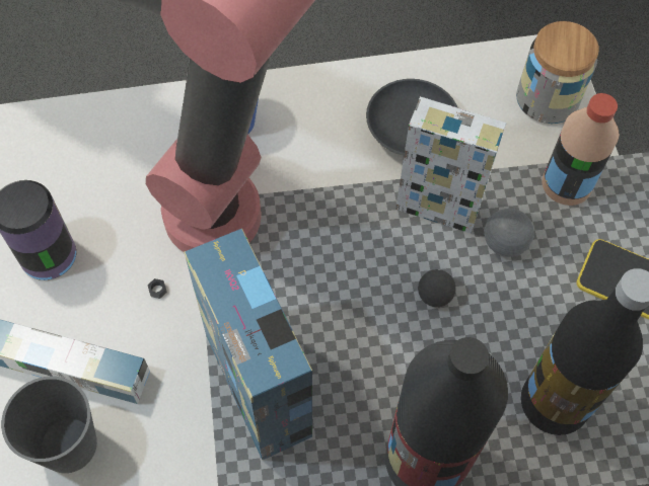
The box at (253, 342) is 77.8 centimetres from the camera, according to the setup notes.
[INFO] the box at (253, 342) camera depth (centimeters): 77.8
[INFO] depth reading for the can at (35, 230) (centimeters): 92.3
